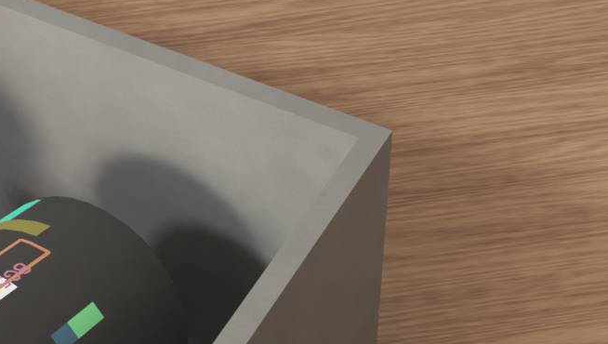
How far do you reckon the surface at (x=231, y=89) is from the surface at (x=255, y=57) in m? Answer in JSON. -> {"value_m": 0.273}
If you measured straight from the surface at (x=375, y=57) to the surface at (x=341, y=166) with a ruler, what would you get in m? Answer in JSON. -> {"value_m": 0.3}
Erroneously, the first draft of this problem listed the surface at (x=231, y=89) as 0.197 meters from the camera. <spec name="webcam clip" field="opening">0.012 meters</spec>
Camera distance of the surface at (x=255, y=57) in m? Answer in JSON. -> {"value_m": 0.603}
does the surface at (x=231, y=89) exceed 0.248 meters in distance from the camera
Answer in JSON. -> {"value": true}
